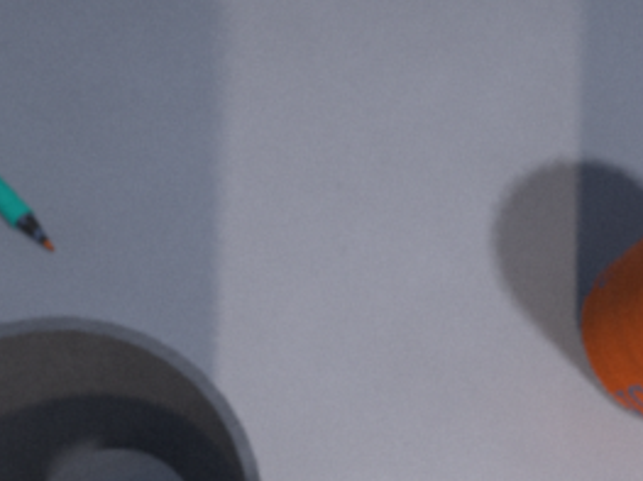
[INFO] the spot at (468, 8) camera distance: 34.6 centimeters
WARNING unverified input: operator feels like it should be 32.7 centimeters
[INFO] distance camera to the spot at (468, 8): 34.6 centimeters
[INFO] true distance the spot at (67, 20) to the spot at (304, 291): 13.8 centimeters
